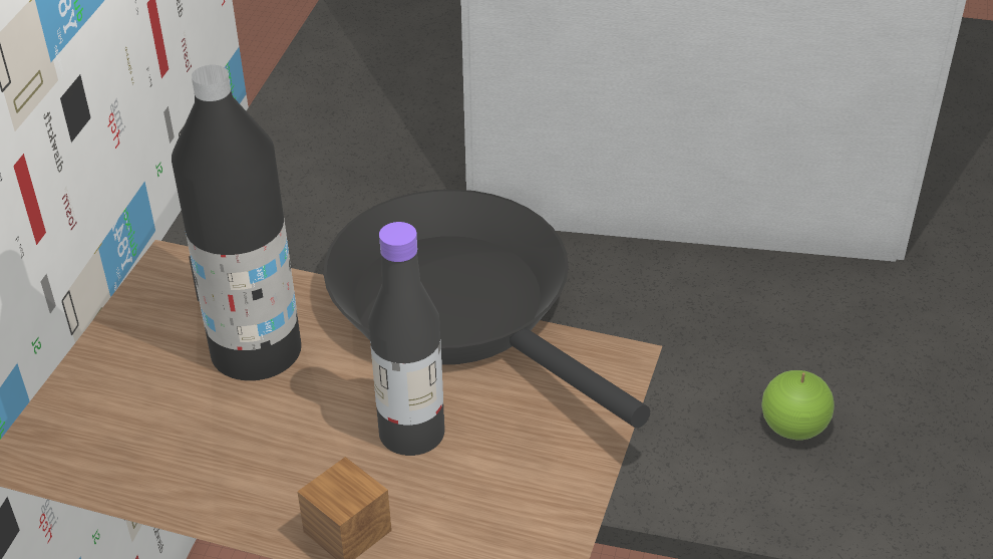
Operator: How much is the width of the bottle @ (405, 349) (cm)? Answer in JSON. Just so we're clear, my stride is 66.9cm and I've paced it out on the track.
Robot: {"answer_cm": 5.9}
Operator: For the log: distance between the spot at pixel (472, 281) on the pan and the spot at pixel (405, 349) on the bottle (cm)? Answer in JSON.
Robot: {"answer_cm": 26.9}
